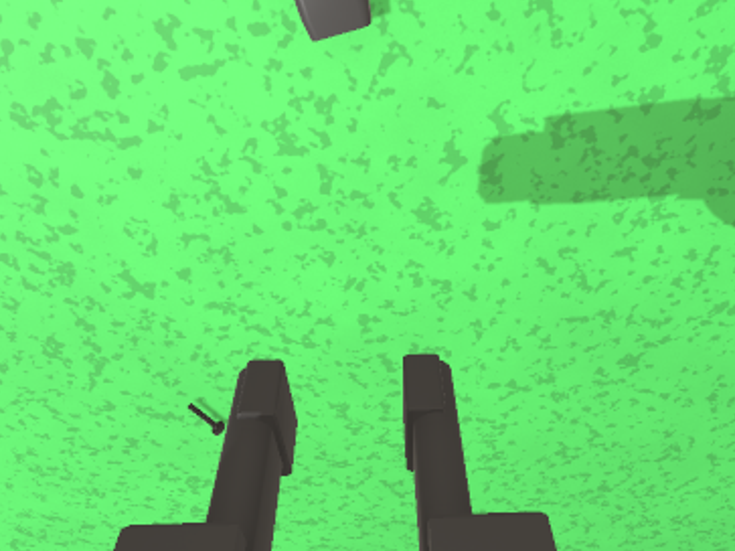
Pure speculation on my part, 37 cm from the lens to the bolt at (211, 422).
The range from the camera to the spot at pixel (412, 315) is 23.4 cm.
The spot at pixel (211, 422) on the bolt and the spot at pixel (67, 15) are 19.9 cm apart.
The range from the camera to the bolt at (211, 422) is 28.2 cm.
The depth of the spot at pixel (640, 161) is 18.2 cm.
